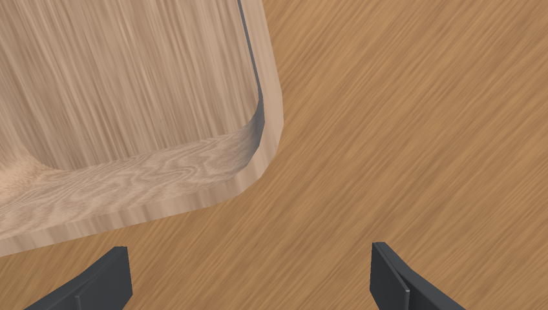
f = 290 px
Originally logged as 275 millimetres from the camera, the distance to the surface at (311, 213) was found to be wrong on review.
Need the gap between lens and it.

~181 millimetres.

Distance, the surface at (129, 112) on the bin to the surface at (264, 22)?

~115 millimetres.

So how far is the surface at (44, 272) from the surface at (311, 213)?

~168 millimetres.

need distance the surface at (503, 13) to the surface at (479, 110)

~53 millimetres.

